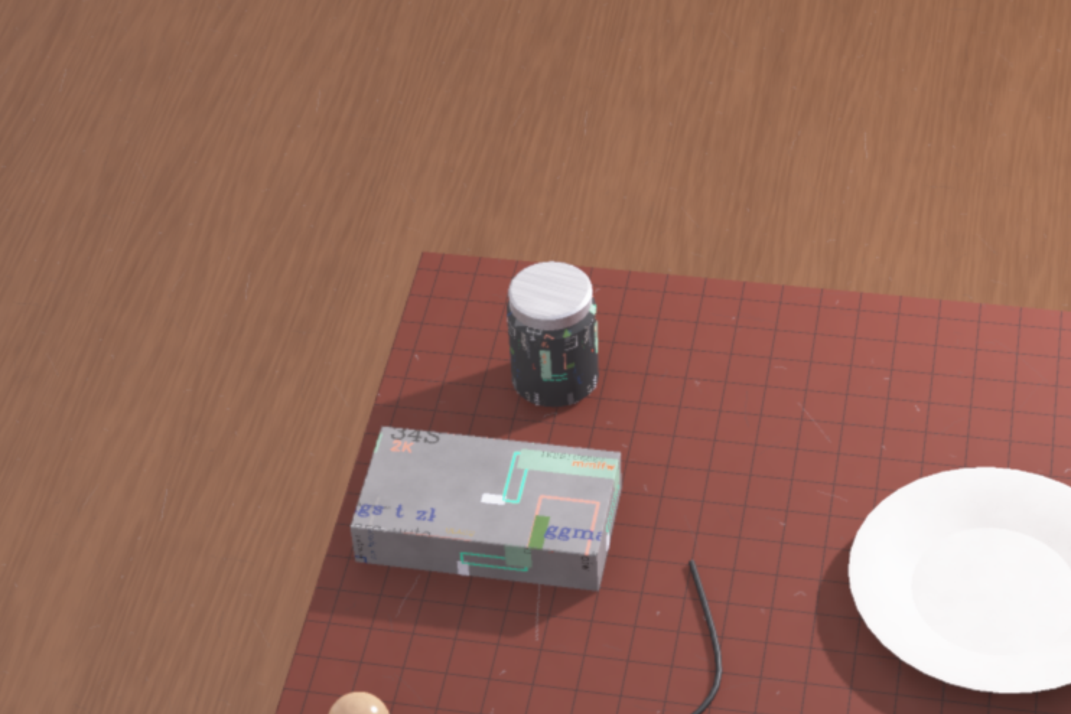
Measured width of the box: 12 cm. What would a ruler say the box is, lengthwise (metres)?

0.21 meters.

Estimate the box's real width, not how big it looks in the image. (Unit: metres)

0.12 meters.

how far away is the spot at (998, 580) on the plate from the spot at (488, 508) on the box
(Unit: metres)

0.41 meters.

